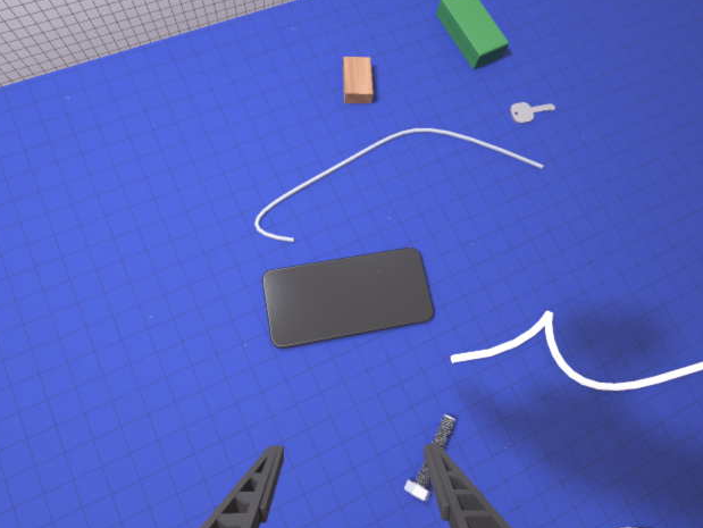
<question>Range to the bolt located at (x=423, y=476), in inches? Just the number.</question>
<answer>15.1</answer>
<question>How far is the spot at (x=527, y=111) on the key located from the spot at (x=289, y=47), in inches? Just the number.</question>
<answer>10.5</answer>
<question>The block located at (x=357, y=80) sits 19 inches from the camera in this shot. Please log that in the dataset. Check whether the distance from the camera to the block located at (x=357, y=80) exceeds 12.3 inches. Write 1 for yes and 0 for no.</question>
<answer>1</answer>
